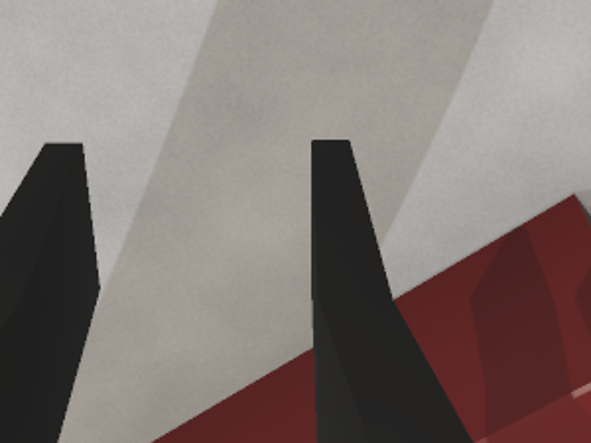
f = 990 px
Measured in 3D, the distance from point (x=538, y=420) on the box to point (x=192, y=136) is 91 mm.
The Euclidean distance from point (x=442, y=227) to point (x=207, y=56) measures 67 mm.
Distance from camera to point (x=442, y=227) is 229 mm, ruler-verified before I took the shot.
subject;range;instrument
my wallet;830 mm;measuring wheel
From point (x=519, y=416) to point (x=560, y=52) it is 74 mm.
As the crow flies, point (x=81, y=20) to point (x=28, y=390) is 131 mm.
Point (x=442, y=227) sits 229 mm from the camera.
